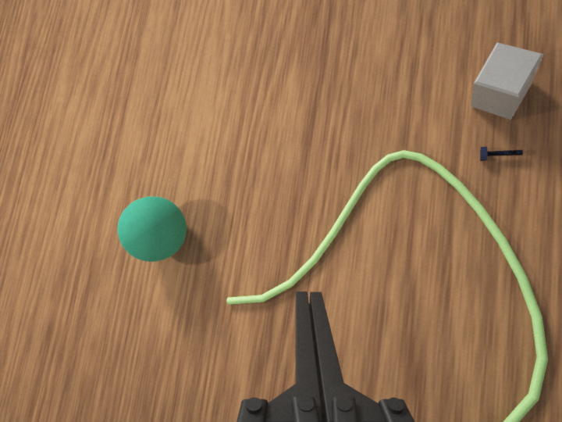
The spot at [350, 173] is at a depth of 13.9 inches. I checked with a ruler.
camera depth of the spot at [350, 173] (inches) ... 13.9
